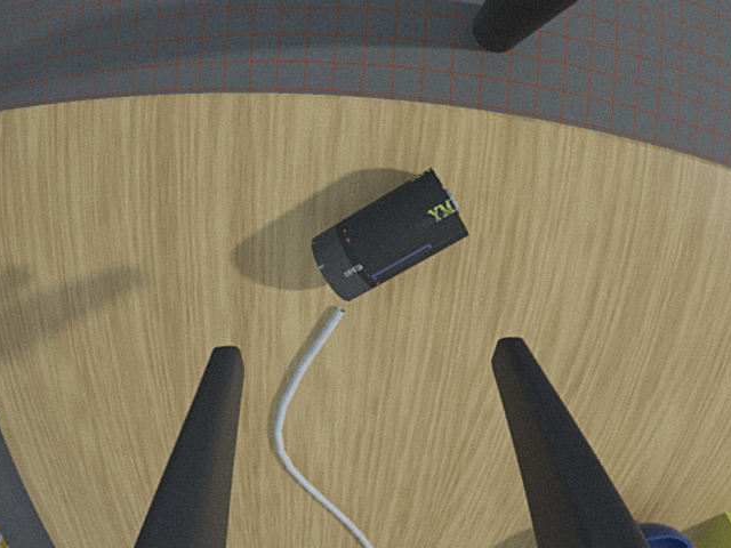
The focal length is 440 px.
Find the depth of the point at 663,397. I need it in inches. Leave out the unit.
8.8
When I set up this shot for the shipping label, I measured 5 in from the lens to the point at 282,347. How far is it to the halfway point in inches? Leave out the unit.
2.5
